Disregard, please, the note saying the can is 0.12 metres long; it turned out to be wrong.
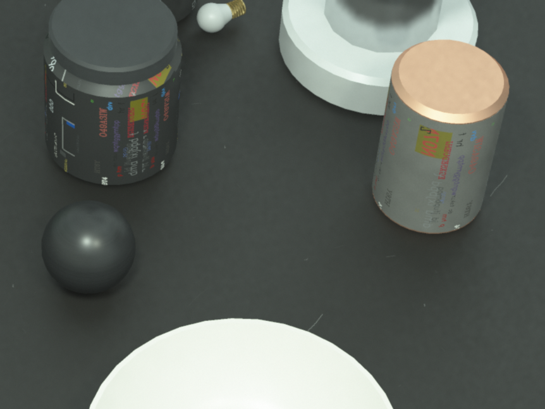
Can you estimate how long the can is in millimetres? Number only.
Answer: 126
